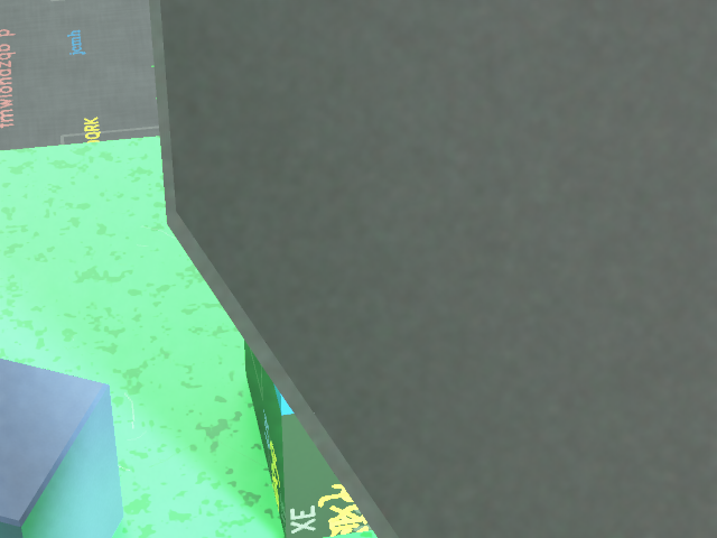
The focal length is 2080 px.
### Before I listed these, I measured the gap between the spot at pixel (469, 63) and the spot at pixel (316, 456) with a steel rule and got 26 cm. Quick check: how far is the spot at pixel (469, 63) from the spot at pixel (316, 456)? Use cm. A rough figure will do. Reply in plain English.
Straight line: 26 cm.

